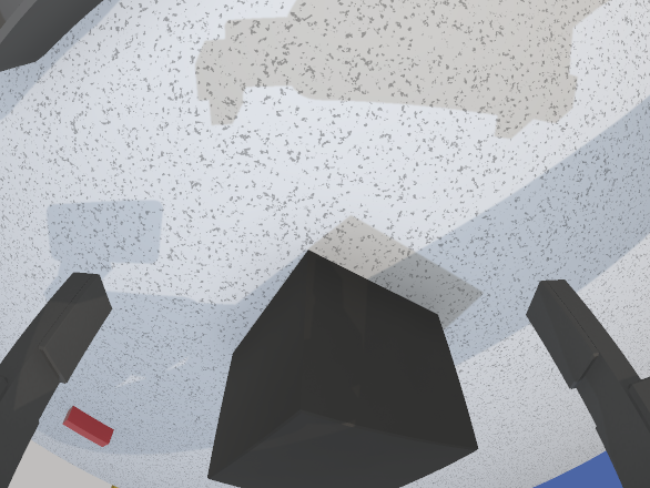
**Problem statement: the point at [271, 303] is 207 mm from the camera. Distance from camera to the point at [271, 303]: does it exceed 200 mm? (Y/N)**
Y

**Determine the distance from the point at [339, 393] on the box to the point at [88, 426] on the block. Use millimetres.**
383 mm

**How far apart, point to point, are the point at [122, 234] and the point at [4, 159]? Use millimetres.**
99 mm

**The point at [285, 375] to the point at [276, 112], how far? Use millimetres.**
113 mm

